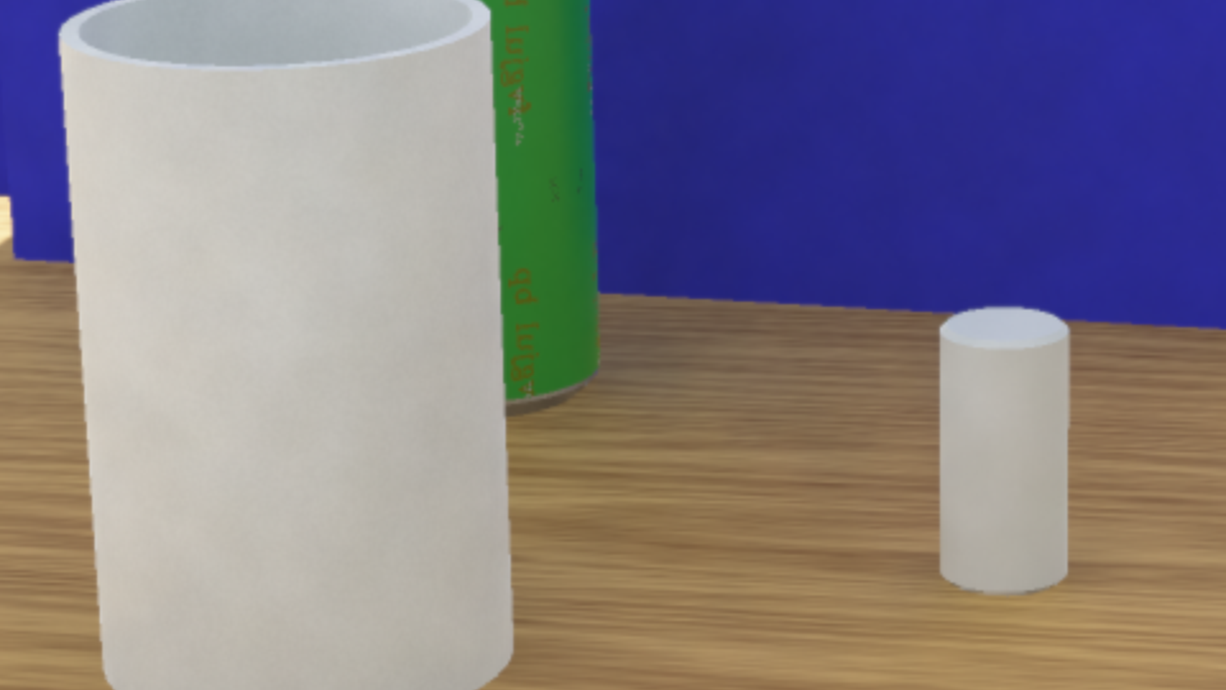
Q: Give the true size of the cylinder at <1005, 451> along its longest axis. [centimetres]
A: Maybe 5.2 cm.
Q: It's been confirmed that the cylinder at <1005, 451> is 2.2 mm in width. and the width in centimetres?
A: Roughly 2.2 cm. The 2.2 mm figure must have the wrong number or unit.
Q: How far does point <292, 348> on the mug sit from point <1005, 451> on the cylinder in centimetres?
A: ~13.8 cm
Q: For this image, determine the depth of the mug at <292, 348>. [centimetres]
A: About 65 cm from the camera.
